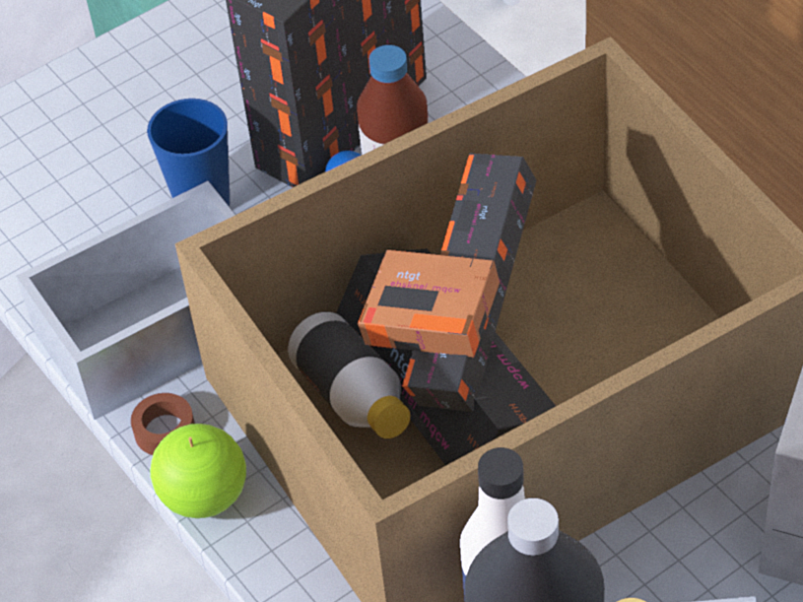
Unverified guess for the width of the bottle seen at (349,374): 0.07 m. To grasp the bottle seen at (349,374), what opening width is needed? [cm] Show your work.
Distance from the camera ≈ 156.7 cm
Endpoints: (326, 401), (376, 353)
Size in the image = sqrt((376 - 326)^2 + (401 - 353)^2) = 69 px
Focal length ≈ 2030 px
Real size = distance from the camera * size in the image / focal length = 156.7 * 69 / 2030 = 5.3 cm
